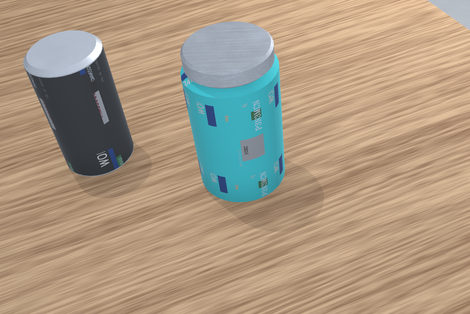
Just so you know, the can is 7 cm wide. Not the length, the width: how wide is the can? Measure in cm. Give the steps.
Physical size ≈ 7.0 cm (from the question)
No estimate is needed, so the answer is 7.0 cm.
